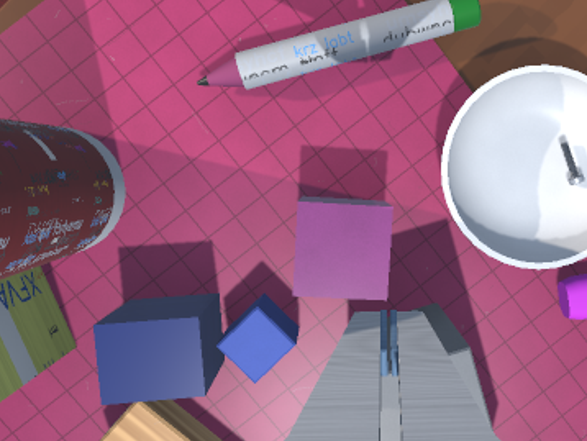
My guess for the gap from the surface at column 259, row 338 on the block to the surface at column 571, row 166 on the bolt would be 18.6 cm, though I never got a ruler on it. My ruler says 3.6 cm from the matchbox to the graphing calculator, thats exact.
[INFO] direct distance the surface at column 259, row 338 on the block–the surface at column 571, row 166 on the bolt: 17 cm
